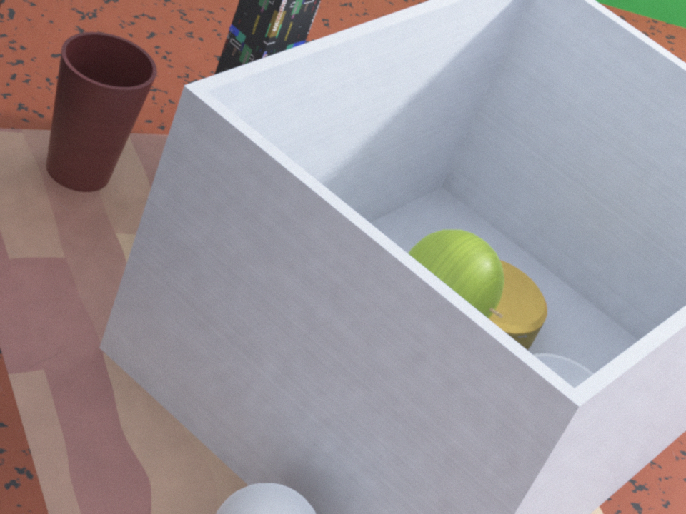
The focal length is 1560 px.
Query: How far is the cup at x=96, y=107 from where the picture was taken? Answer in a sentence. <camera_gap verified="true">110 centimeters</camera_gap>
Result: Along the camera's viewing axis, the cup at x=96, y=107 is 110 centimeters out.
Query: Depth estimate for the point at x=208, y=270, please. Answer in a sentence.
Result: The point at x=208, y=270 is at a depth of 94.9 centimeters.
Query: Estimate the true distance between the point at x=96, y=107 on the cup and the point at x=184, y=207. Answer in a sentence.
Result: The segment joining the point at x=96, y=107 on the cup and the point at x=184, y=207 has a length of 19 centimeters.
